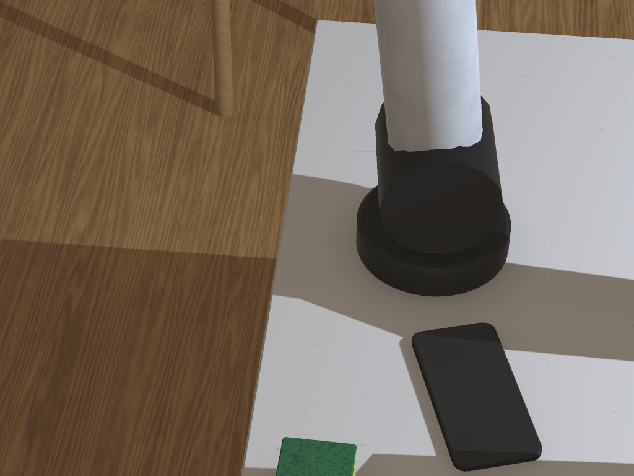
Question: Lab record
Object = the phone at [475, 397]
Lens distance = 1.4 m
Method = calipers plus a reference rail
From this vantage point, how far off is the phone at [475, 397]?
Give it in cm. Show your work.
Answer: Distance = 140.0 cm (your figure)
There's nothing to calculate: the depth is 140.0 cm.
